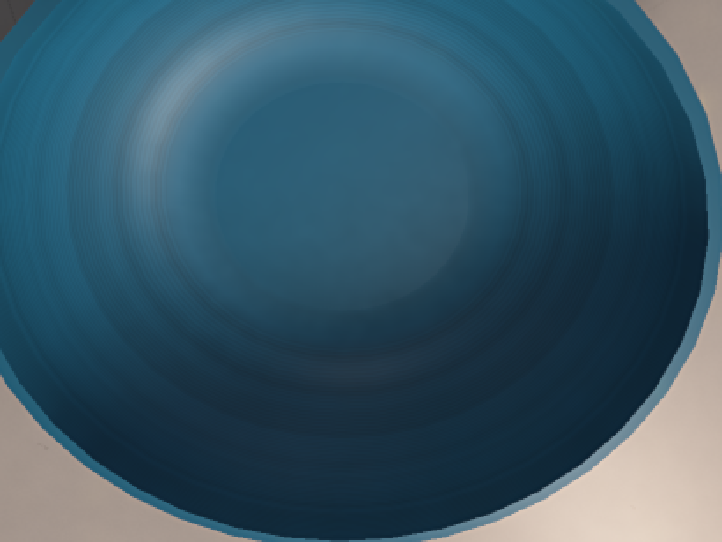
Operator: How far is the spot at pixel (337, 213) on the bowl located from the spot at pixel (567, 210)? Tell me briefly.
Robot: Just about 5.4 cm.
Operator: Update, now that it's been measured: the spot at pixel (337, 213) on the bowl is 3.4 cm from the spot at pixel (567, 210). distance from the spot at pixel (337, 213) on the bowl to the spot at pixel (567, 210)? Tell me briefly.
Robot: It comes to 3.4 cm.
